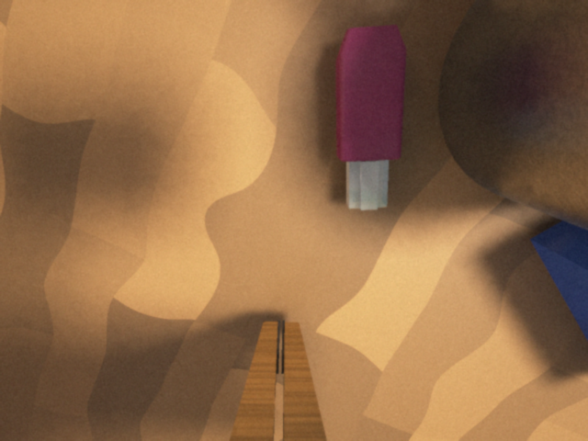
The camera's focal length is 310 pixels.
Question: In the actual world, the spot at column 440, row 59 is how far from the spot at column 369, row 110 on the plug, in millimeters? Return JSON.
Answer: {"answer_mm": 30}

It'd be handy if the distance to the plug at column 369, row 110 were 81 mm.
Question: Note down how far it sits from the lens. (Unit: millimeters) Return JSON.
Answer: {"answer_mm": 84}

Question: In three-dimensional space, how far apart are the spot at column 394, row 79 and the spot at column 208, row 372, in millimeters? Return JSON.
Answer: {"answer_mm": 130}

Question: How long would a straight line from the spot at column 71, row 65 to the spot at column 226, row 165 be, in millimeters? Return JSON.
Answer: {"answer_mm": 56}

